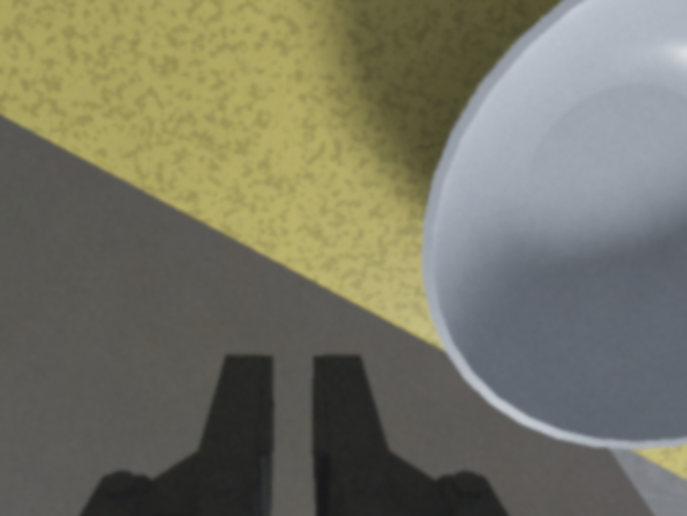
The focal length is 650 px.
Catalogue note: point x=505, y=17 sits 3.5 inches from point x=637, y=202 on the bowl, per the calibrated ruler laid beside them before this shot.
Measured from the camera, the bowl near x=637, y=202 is 10.2 inches away.
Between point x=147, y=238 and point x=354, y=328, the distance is 12 inches.
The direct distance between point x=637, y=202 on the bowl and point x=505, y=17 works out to 3.5 inches.
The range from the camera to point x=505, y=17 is 8.9 inches.
